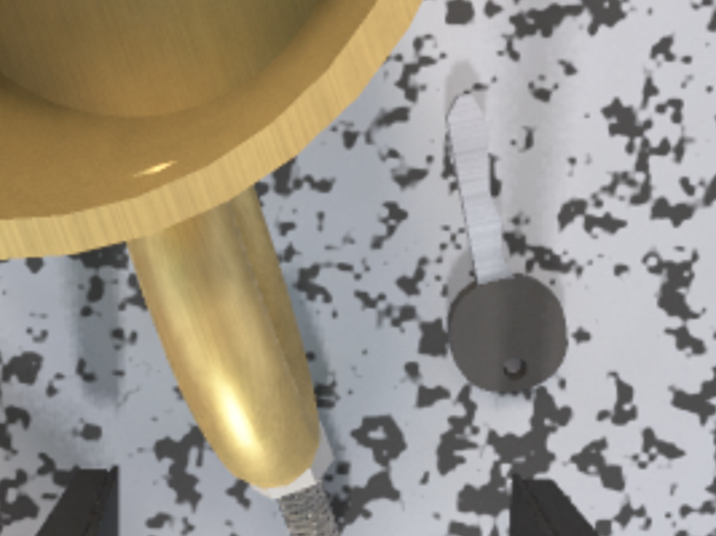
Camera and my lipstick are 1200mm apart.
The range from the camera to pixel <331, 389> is 163mm.
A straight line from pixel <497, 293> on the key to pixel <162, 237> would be 88mm long.
